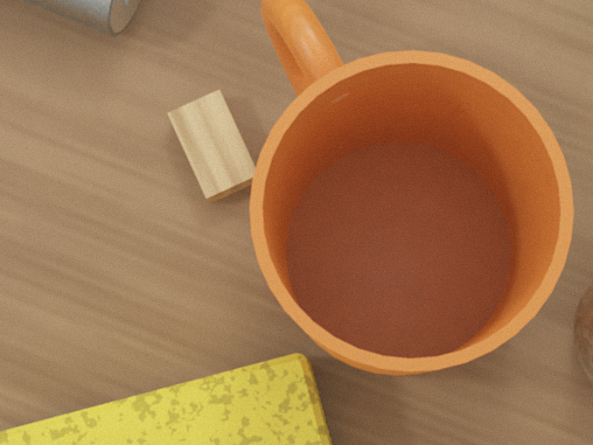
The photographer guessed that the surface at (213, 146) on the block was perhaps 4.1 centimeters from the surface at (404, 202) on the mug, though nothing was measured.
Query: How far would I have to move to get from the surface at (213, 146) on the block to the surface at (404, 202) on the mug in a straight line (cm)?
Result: 6.1 centimeters.
